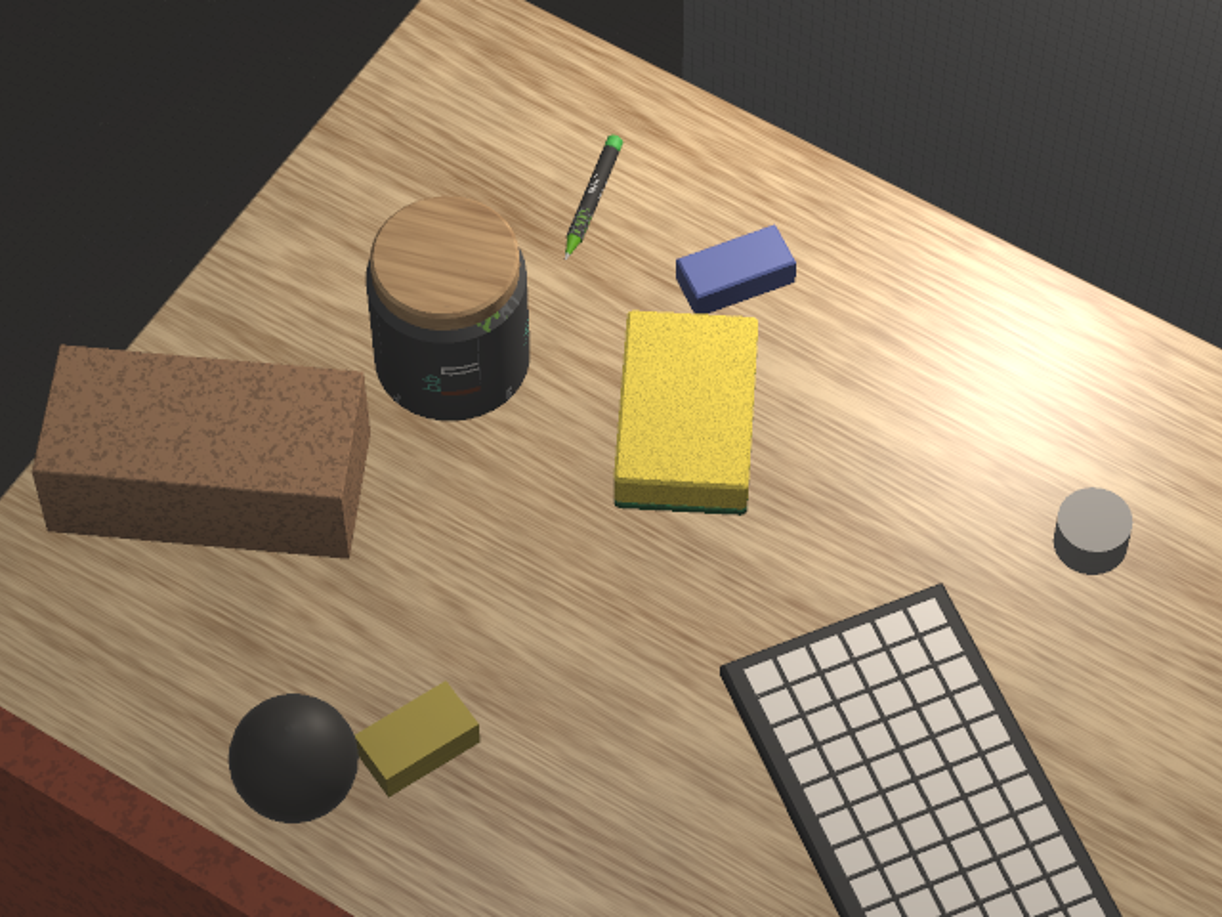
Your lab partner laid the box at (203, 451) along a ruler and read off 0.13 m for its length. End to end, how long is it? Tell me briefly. It's 0.13 m long.
